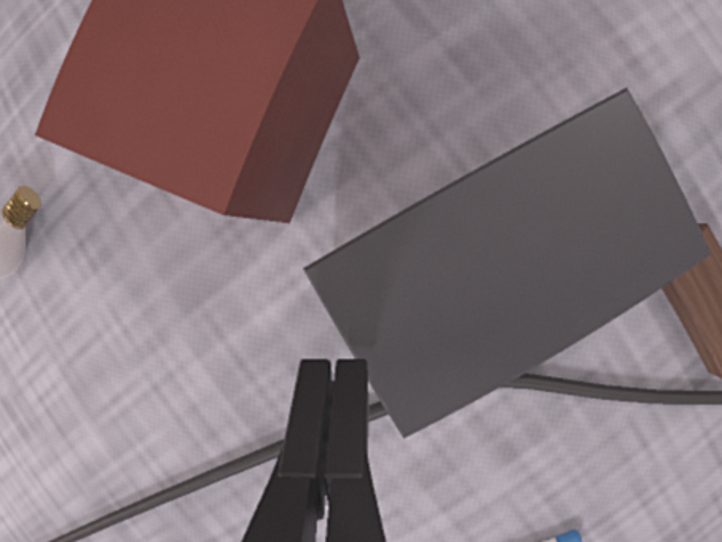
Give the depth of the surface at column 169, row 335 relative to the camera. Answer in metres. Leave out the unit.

0.172

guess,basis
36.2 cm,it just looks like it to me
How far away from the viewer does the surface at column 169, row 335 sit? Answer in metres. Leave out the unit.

0.172

